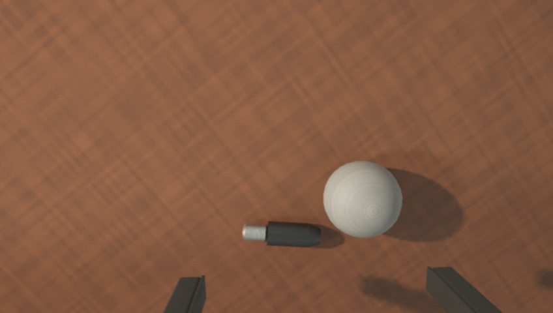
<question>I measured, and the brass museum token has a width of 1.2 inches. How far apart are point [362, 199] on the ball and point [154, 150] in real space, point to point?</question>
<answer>around 4.5 inches</answer>
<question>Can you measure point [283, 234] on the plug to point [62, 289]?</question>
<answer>around 5.4 inches</answer>
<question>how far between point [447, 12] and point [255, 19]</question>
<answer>around 4.1 inches</answer>
